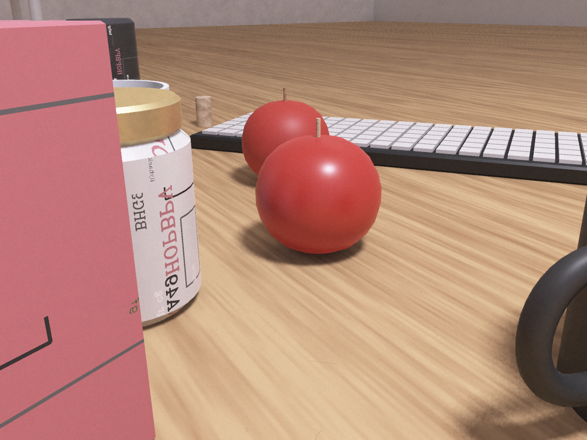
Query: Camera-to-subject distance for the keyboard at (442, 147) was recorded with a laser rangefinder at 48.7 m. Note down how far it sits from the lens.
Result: That 48.7 m doesn't fit this picture. I'd estimate 48.7 cm.
